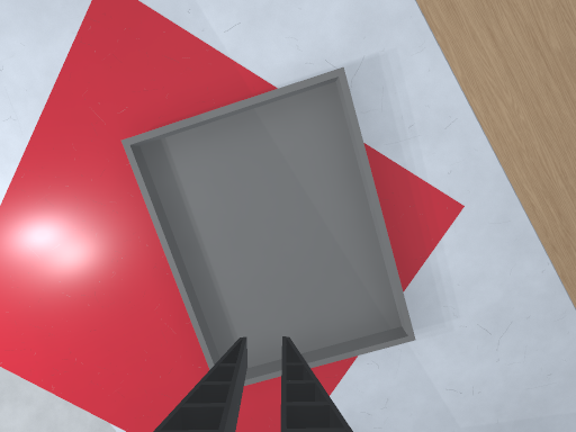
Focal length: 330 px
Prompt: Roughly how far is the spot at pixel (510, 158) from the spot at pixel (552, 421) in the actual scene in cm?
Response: Roughly 79.9 cm in a straight line.

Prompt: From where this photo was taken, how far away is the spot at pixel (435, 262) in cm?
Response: Around 36.4 cm.

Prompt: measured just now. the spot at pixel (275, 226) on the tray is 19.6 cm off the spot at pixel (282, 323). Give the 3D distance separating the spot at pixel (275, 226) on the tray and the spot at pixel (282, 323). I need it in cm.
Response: No need to estimate: it's 19.6 cm.

